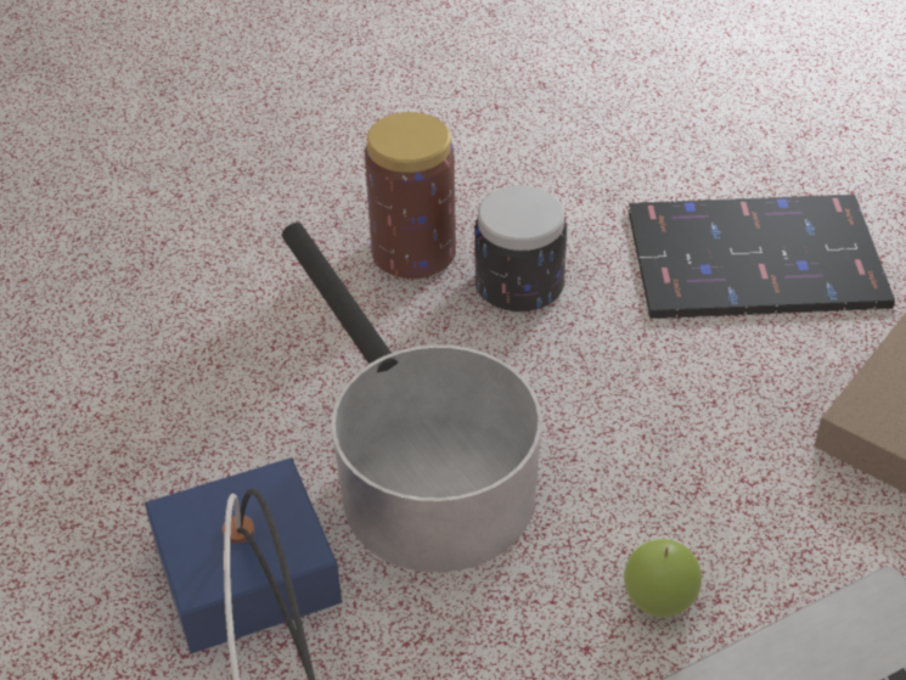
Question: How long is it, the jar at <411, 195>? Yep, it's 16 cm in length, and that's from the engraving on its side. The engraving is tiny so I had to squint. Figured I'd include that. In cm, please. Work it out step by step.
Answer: Physical size ≈ 16.0 cm (given)
No estimate is needed, so the answer is 16.0 cm.
